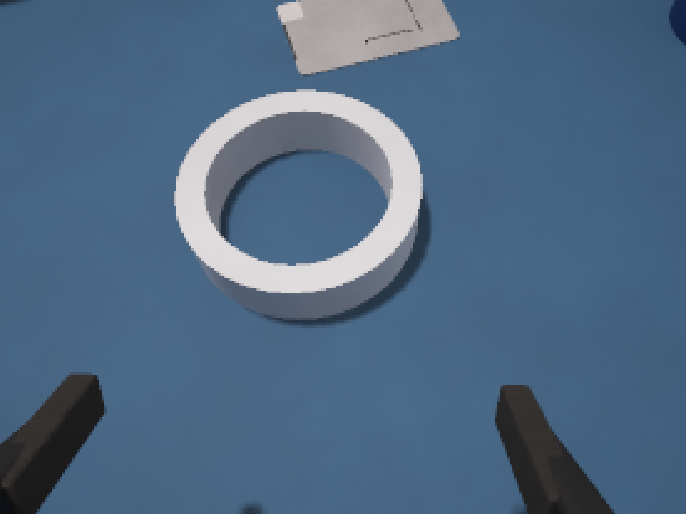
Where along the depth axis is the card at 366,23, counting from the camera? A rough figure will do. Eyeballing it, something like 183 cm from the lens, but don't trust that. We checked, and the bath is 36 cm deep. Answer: About 31 cm
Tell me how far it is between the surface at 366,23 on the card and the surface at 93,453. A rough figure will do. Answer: About 25 cm
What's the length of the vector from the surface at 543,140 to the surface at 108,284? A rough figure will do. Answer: About 21 cm
